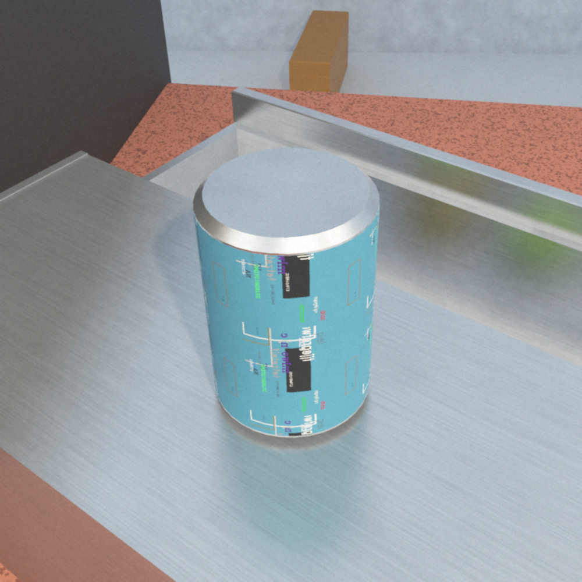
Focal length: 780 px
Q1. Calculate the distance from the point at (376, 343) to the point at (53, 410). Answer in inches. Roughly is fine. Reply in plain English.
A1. Looks like 6 inches.

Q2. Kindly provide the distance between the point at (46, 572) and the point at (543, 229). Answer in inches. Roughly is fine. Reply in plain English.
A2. It comes to 15 inches.

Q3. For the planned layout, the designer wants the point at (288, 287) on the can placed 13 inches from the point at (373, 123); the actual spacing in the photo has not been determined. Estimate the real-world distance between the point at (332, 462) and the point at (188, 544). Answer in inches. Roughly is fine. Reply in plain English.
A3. About 3 inches, straight-line.

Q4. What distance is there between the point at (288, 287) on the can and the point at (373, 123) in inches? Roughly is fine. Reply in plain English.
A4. Approximately 27 inches.

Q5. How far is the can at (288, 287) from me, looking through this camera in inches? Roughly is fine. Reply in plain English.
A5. 11 inches from the camera.

